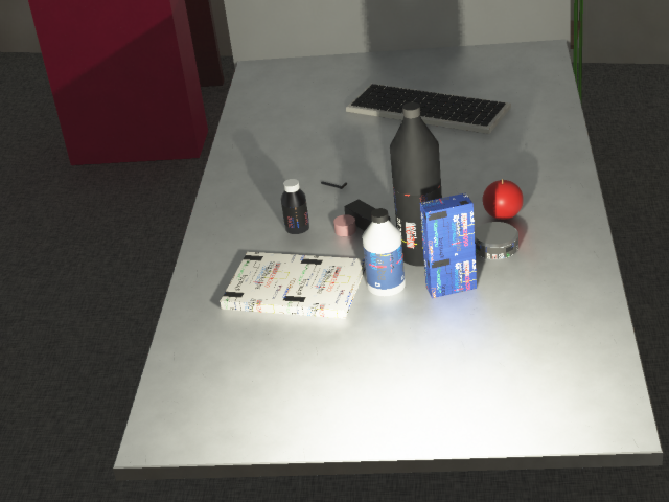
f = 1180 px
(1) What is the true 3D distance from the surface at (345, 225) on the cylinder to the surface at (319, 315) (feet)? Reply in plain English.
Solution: About 0.9 ft, straight-line.
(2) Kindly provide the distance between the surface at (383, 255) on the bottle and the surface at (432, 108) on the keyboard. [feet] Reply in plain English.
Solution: Straight line: 2.3 ft.
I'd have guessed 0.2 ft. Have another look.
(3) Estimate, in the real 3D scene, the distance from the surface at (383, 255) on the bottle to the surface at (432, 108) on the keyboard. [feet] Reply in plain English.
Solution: That's roughly 2.3 ft.
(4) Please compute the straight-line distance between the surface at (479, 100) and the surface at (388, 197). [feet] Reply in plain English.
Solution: About 1.4 ft.
